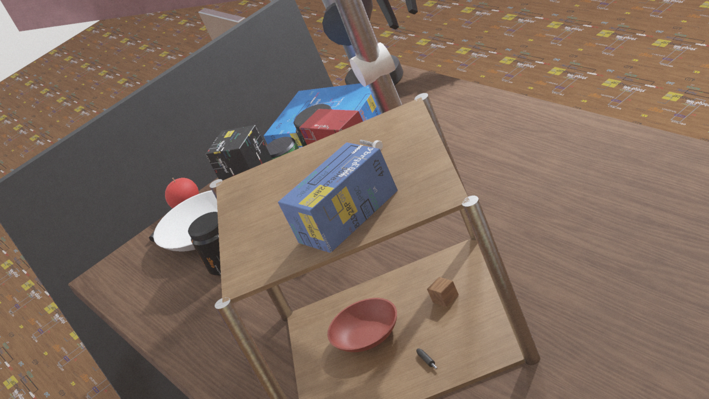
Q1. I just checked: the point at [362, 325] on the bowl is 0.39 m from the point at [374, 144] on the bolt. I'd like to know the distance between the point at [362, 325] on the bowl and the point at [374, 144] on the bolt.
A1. 0.39 m

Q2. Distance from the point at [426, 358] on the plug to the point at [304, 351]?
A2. 0.29 m

